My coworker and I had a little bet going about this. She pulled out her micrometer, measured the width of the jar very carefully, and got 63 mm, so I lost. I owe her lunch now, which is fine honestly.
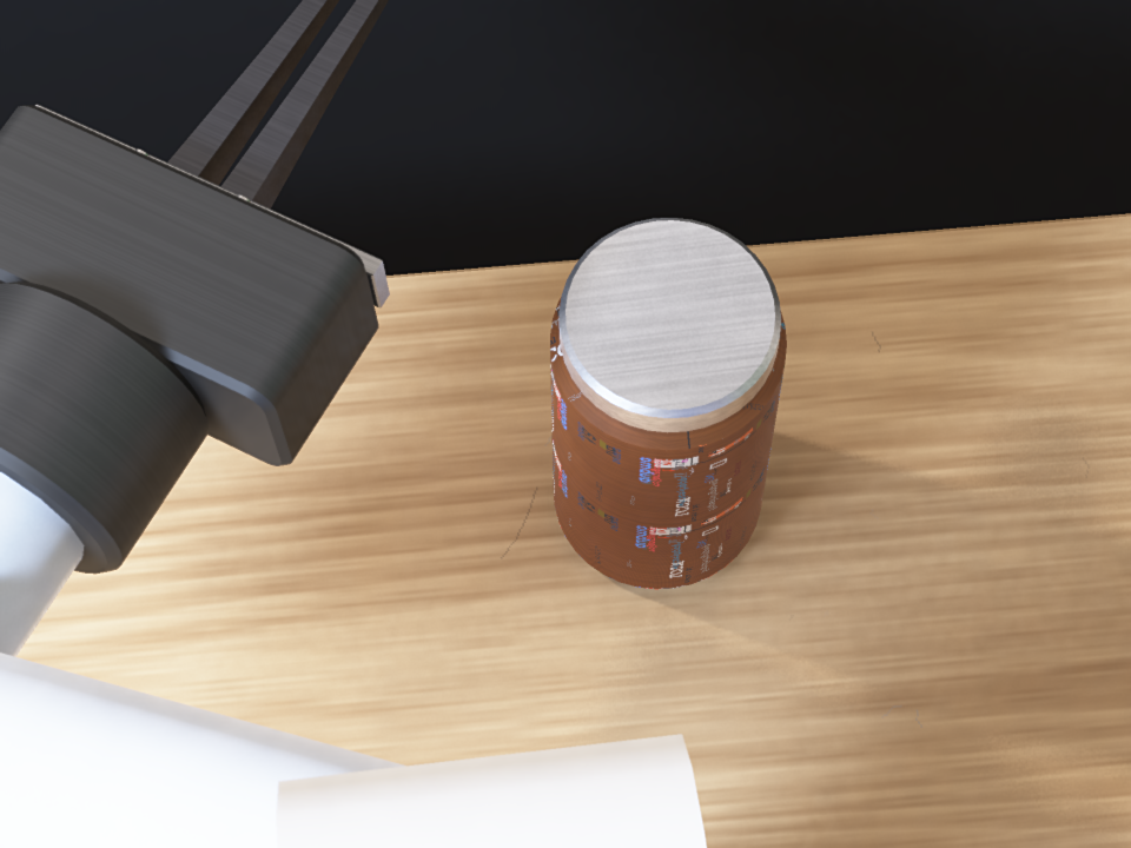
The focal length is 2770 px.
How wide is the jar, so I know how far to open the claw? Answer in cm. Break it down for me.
Physical size ≈ 6.3 cm, as given
No estimate is needed, so the answer is 6.3 cm.
